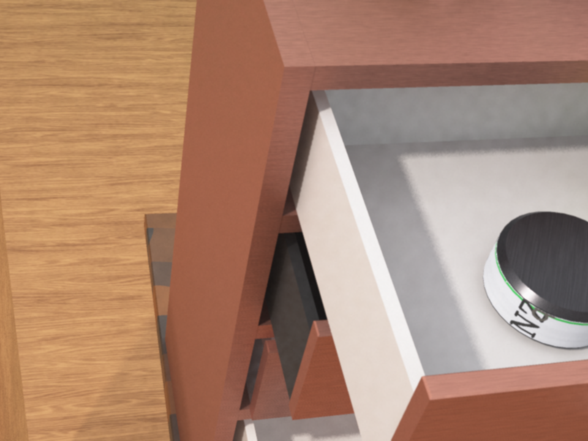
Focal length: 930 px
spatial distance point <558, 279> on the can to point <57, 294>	1858 millimetres.
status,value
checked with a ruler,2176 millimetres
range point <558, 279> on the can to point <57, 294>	2176 millimetres.
